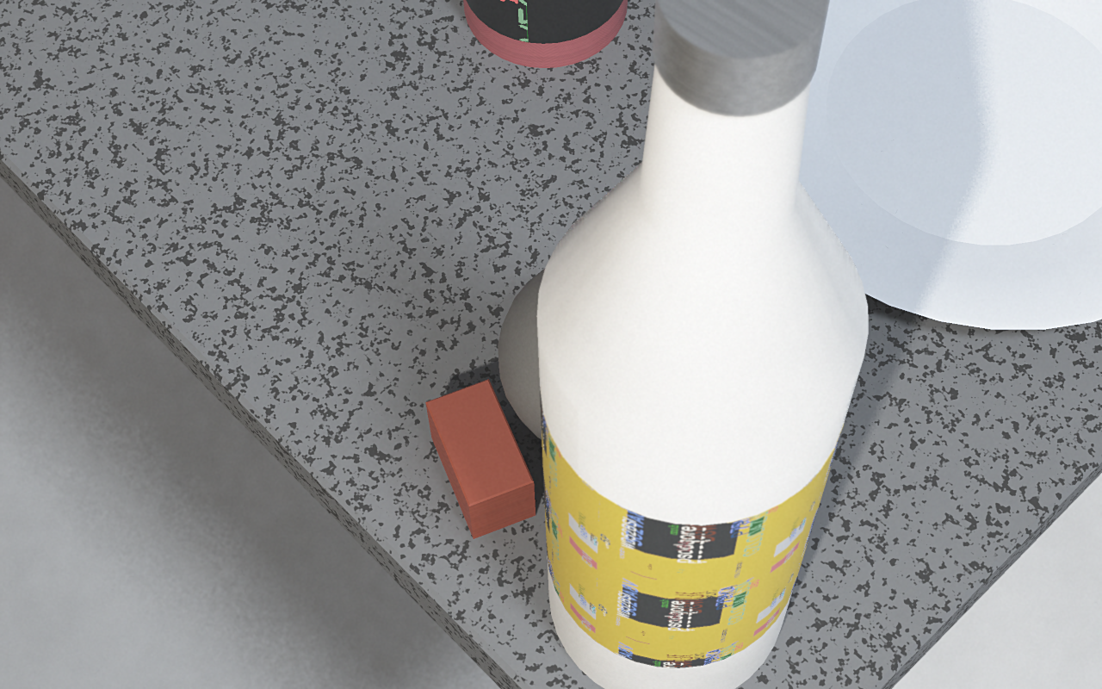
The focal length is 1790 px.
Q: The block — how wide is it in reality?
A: approx. 25 mm
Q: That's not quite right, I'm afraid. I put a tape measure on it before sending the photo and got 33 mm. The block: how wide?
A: 33 mm
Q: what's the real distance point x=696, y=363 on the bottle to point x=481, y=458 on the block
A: approx. 270 mm
